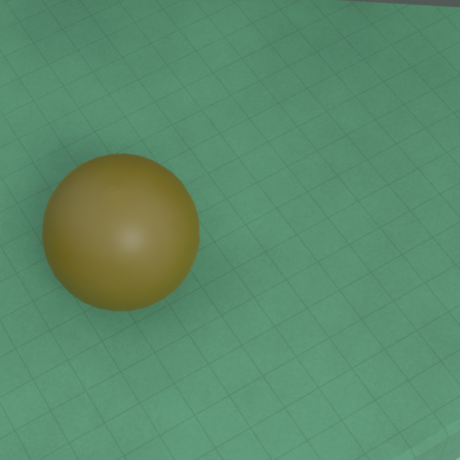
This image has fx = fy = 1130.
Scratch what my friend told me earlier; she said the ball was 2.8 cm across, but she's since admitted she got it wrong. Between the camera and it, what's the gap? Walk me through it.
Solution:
Physical size ~ 3.9 cm
Opposite edges: (42, 232), (199, 232)
Size in the image = 199 - 42 = 157 px
Depth = focal length * physical size / size in the image = 1130 * 3.9 / 157 = 28.1 cm
